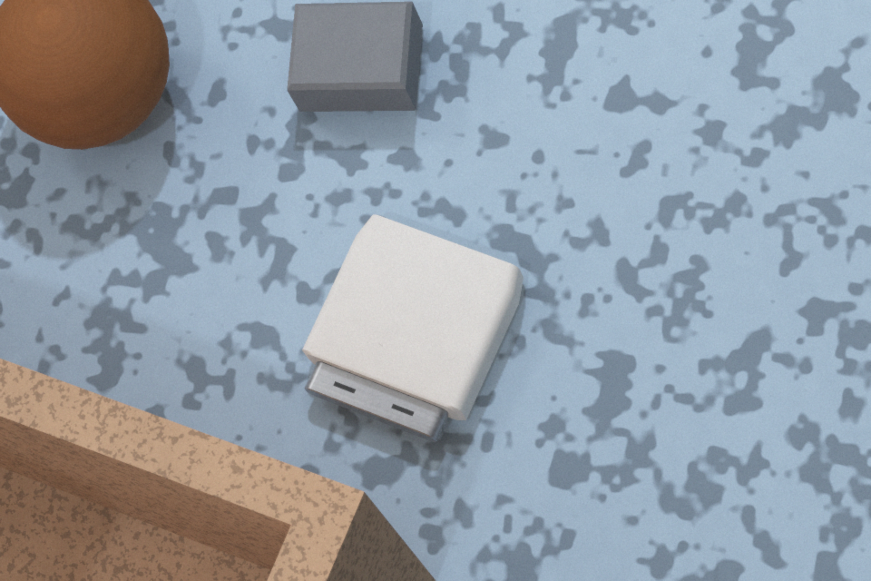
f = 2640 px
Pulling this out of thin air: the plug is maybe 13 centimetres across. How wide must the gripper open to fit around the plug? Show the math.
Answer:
Distance from the camera ≈ 59.4 cm
Edge pixels: (328, 296), (492, 360)
Span in the image = √((492 - 328)² + (360 - 296)²) = 176 px
Actual span = distance from the camera · span in the image / focal length = 59.4 · 176 / 2640 = 4.0 cm
